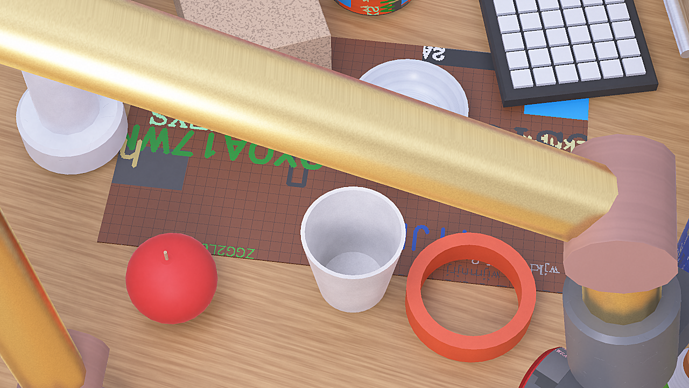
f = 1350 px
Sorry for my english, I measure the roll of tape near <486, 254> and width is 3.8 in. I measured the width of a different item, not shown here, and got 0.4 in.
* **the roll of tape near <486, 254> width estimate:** 3.8 in
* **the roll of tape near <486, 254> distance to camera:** 40.9 in
